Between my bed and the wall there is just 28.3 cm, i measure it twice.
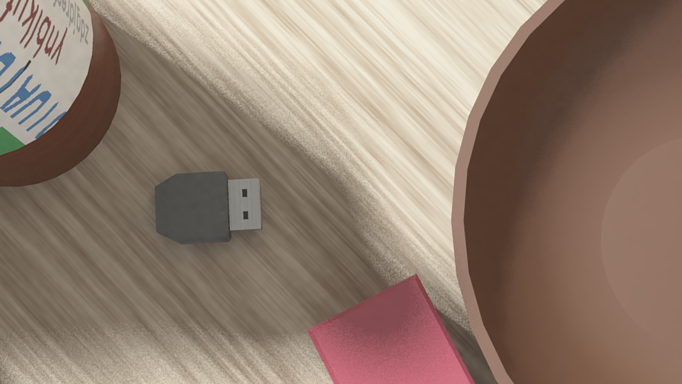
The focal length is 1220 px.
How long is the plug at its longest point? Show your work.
Distance from the camera ≈ 33.2 cm
Endpoints: (155, 210), (261, 204)
Span in pixels = sqrt((261 - 155)^2 + (210 - 204)^2) = 106 px
Actual span = distance from the camera * span in pixels / focal length = 33.2 * 106 / 1220 = 2.9 cm
